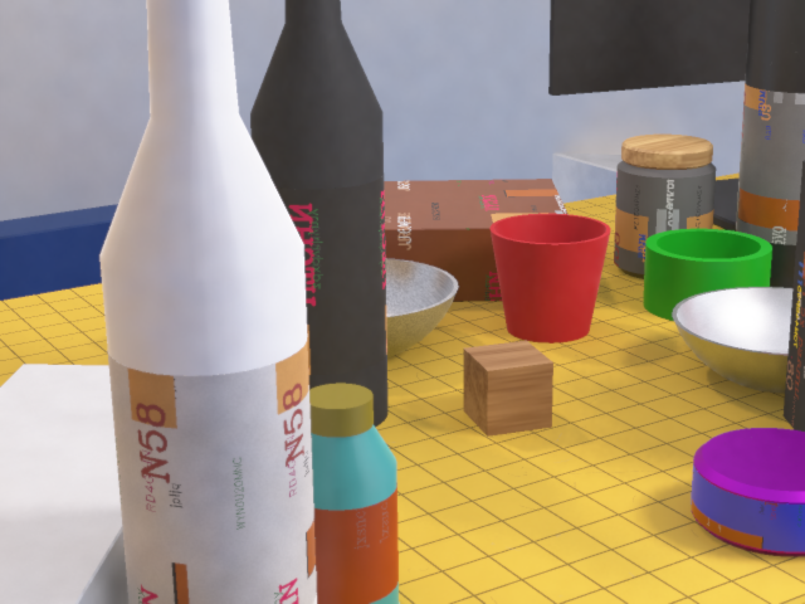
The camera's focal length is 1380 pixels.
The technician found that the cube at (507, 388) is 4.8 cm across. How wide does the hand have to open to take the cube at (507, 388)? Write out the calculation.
True span ~ 4.8 cm (as stated)
Answer: 4.8 cm
